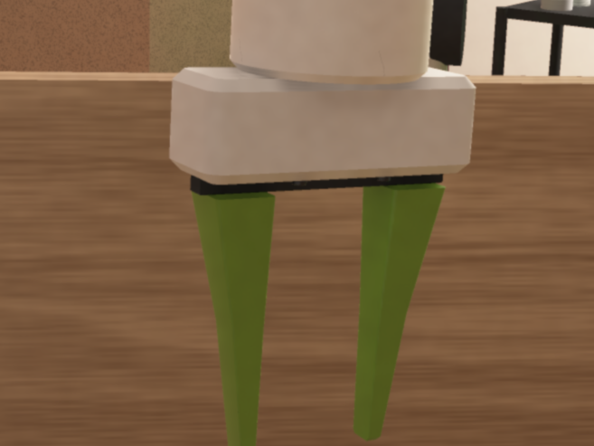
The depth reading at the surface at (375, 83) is 477 mm.
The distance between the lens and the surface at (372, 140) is 497 mm.
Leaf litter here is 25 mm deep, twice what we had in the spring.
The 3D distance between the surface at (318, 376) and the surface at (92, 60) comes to 357 mm.
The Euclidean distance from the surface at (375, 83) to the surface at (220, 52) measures 557 mm.
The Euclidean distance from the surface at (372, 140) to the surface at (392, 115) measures 12 mm.
